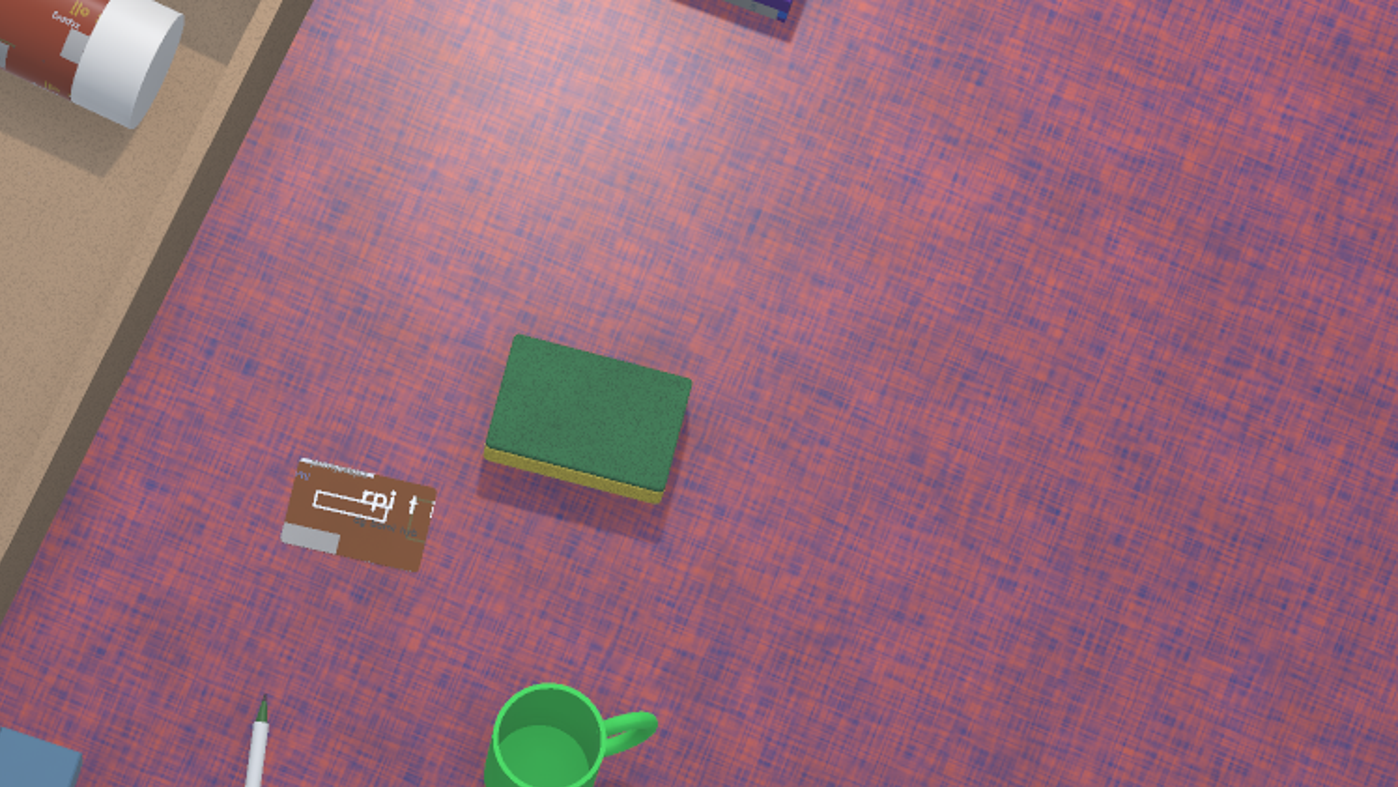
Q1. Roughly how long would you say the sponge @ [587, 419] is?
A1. Roughly 0.4 feet

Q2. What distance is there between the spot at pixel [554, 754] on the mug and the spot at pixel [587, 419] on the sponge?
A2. Roughly 0.7 feet

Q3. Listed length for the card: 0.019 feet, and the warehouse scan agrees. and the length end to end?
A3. It looks closer to 0.3 feet, so I'd double-check that 0.019 feet.

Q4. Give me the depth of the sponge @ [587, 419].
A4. Roughly 10.5 feet

